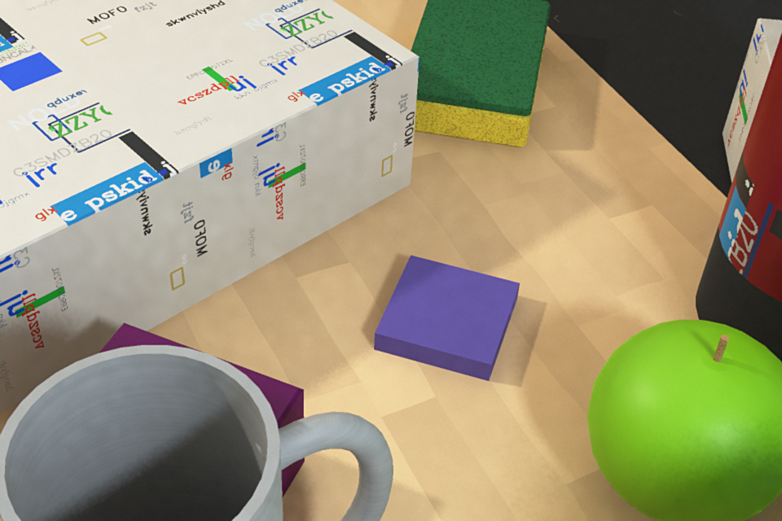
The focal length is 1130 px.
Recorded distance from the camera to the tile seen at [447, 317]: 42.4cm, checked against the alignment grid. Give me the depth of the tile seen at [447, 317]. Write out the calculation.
Distance from the camera = 42.4 cm (your figure)
So the depth is 42.4 cm.
